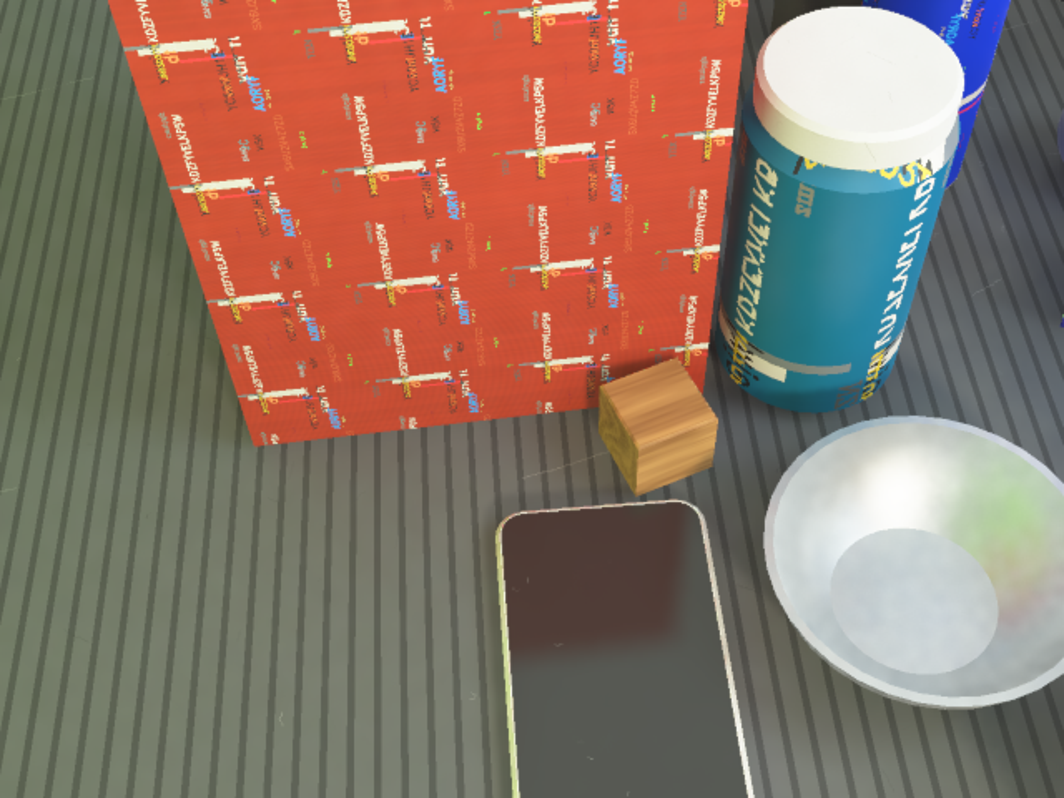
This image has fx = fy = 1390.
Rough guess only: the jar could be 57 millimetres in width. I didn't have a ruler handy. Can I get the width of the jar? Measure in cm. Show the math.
Depth ≈ 45.2 cm
Opposite edges: (734, 180), (930, 237)
Apparent size = √((930 - 734)² + (237 - 180)²) = 204 px
True size = depth × apparent size / focal length = 45.2 × 204 / 1390 = 6.6 cm
